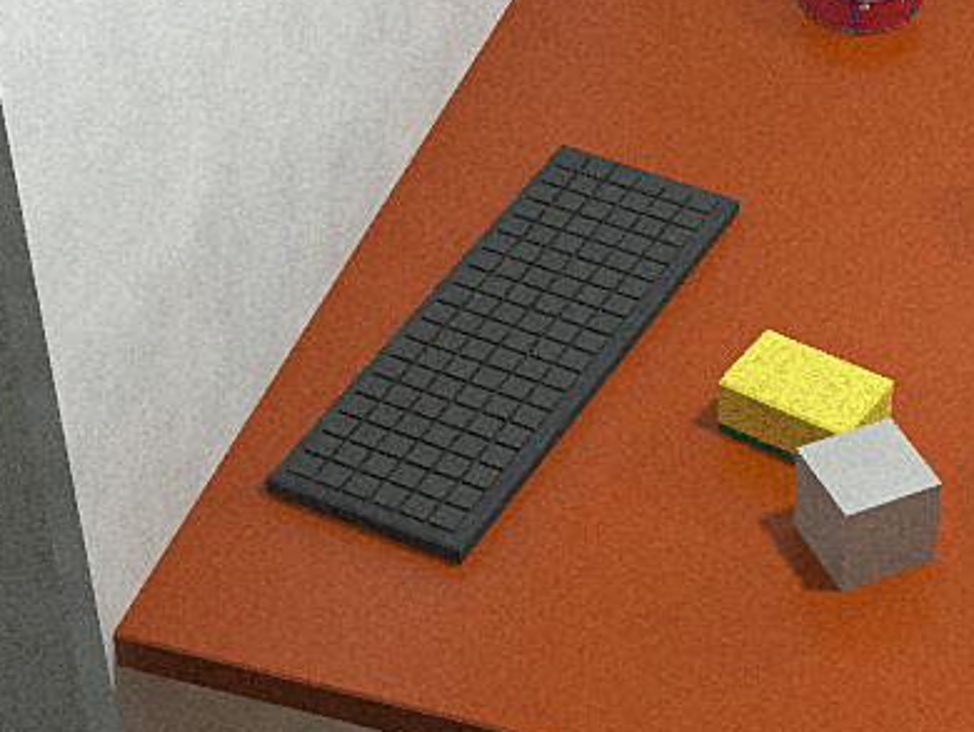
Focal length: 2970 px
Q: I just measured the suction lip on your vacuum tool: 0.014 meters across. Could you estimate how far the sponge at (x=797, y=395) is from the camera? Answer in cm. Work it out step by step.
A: Physical size: about 8.4 cm
Opposite edges: (728, 374), (855, 427)
Size in pixels = sqrt((855 - 728)^2 + (427 - 374)^2) = 138 px
Depth = focal length * physical size / size in pixels = 2970 * 8.4 / 138 = 180.8 cm
